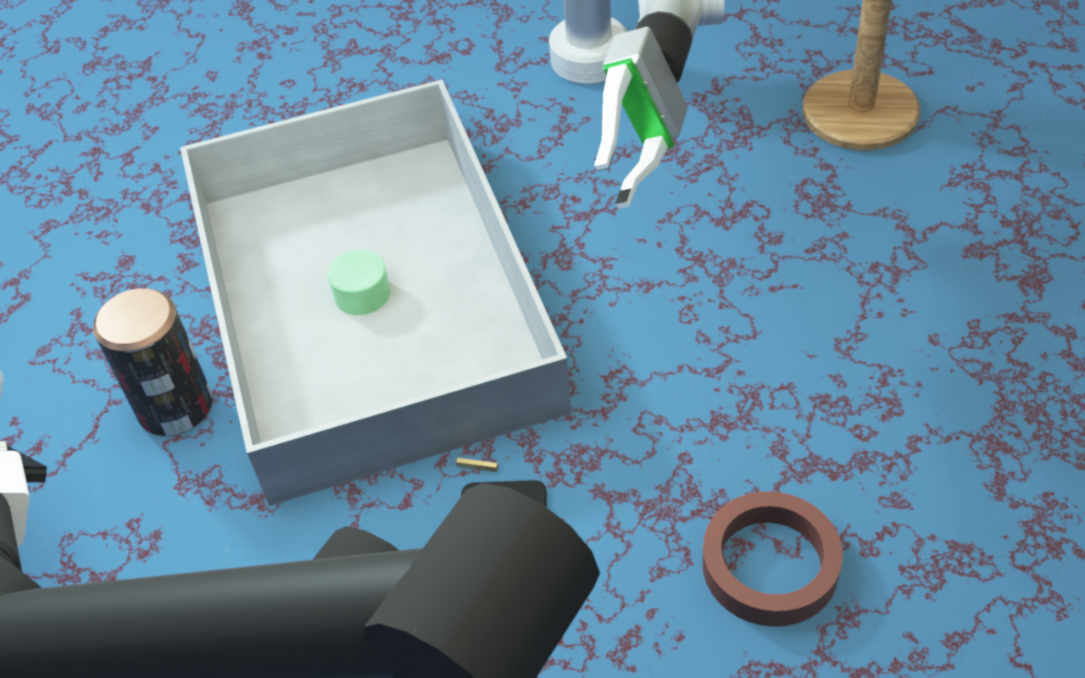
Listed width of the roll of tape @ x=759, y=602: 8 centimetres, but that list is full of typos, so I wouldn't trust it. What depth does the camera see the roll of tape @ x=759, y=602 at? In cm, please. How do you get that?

Real span ≈ 10.2 cm
Edge pixels: (703, 552), (841, 566)
Span in pixels = √((841 − 703)² + (566 − 552)²) = 139 px
Focal length ≈ 1290 px
Depth = focal length × real span ÷ span in pixels = 1290 × 10.2 ÷ 139 = 94.7 cm
